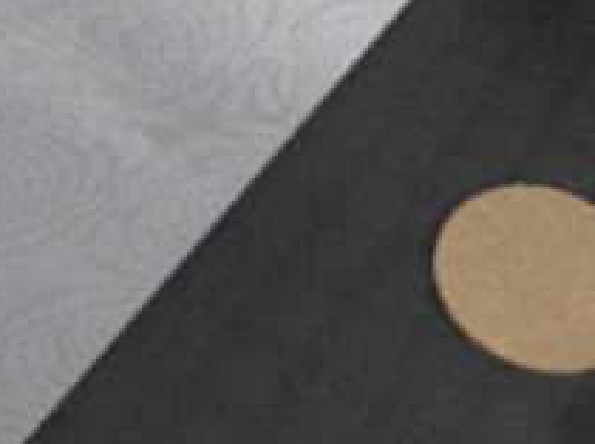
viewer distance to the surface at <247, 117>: 51.3in
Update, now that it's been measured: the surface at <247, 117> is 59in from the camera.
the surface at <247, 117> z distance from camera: 59in
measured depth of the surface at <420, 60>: 15.8in
